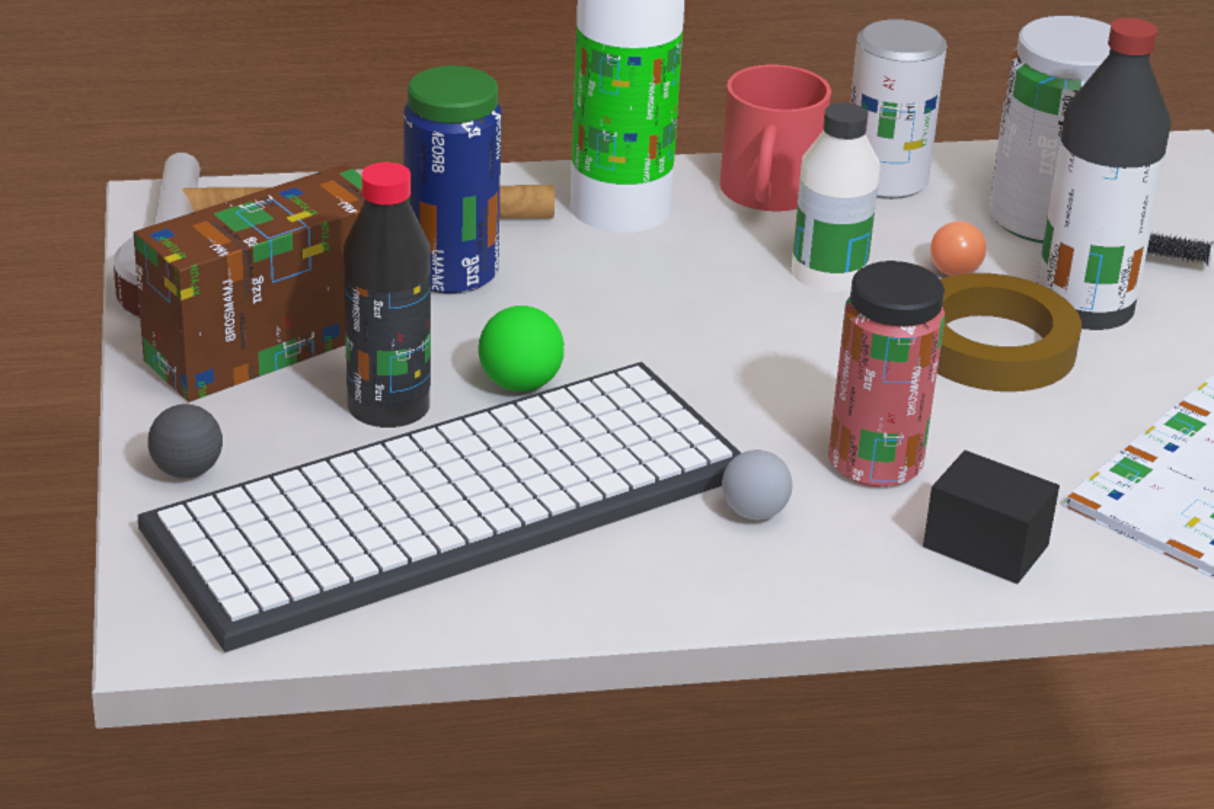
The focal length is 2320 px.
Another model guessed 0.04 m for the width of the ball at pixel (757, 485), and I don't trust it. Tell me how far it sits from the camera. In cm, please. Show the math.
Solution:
Actual size ~ 4.1 cm
Edge pixels: (733, 460), (781, 508)
Size in pixels = sqrt((781 - 733)**2 + (508 - 460)**2) = 68 px
Distance = focal length * actual size / size in pixels = 2320 * 4.1 / 68 = 139.9 cm
